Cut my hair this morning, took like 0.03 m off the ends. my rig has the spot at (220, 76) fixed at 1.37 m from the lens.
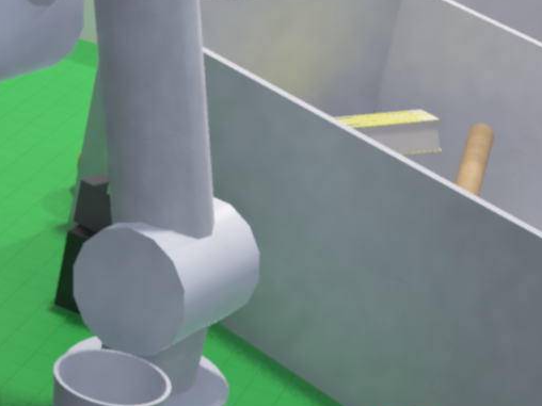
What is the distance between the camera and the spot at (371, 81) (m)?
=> 1.68 m
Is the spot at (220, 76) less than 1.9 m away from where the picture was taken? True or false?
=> true
